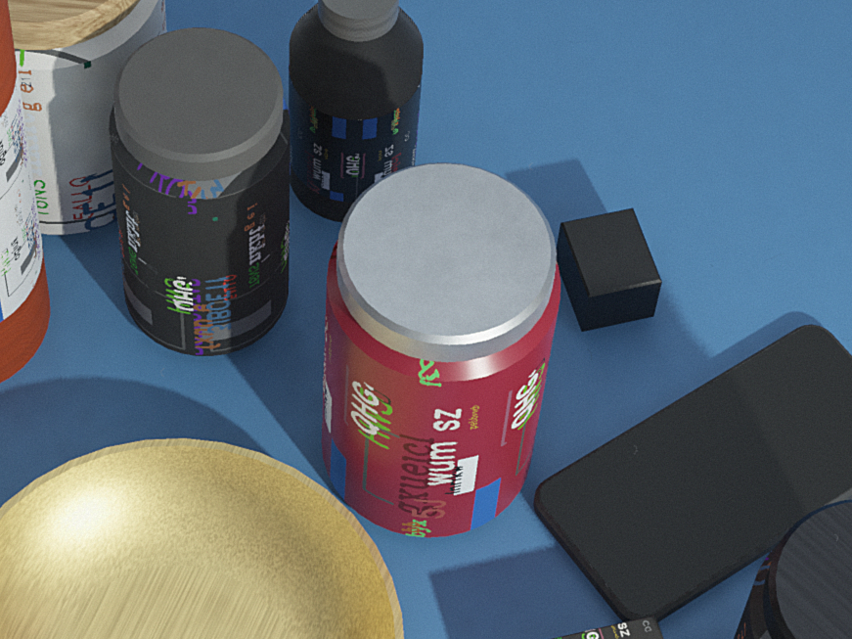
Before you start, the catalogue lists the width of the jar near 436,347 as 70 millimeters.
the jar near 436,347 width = 70 millimeters
